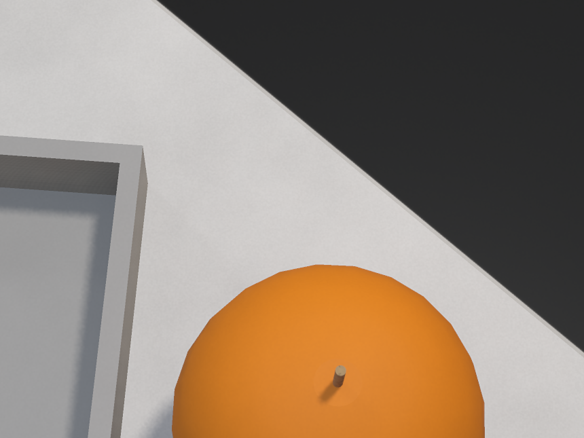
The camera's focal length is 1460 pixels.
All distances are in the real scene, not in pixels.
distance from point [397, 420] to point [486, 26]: 114.8 cm
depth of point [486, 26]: 145.6 cm
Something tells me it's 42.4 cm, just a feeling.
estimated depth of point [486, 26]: 145.6 cm
